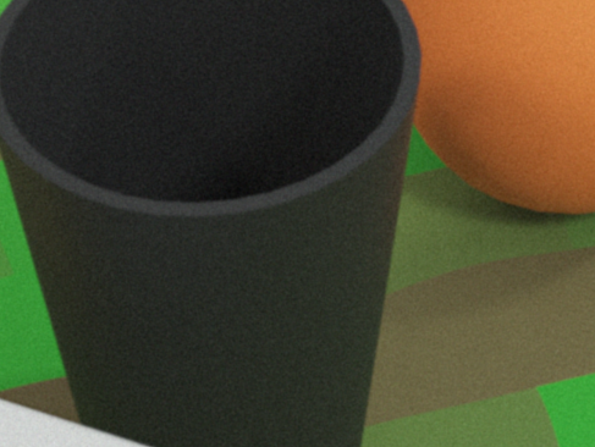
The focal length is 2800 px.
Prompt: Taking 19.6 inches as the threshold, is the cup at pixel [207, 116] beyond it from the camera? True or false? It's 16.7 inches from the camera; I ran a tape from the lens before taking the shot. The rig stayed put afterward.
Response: False

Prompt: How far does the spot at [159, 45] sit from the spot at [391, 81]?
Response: It comes to 1.6 inches.

